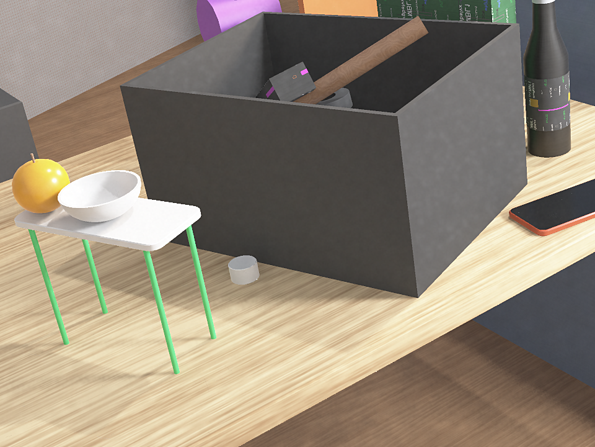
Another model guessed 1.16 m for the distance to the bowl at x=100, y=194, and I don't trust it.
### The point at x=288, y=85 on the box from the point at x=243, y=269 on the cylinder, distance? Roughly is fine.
Just about 0.24 m.

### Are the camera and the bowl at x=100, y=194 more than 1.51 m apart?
No

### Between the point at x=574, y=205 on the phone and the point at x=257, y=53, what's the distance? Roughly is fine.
They're about 0.51 m apart.

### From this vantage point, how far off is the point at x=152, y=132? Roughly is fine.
About 1.25 m.

